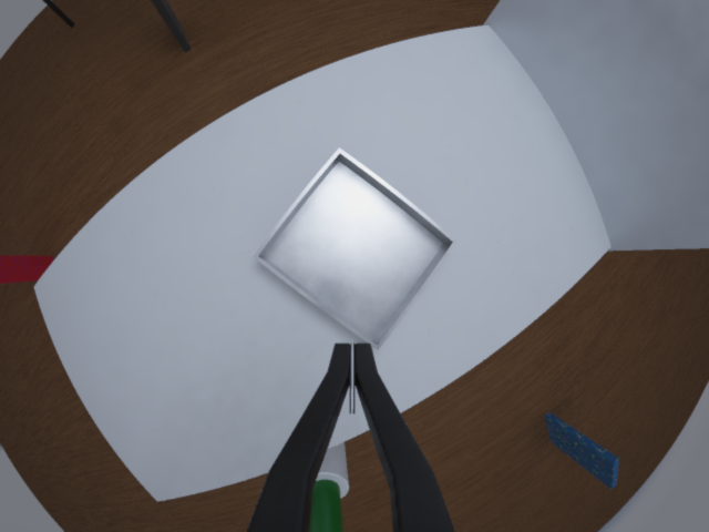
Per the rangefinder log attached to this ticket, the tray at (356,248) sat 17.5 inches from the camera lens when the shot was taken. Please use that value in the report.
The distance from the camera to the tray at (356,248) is 17.5 inches.
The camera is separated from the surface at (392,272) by 17.7 inches.
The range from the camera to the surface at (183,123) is 42.6 inches.
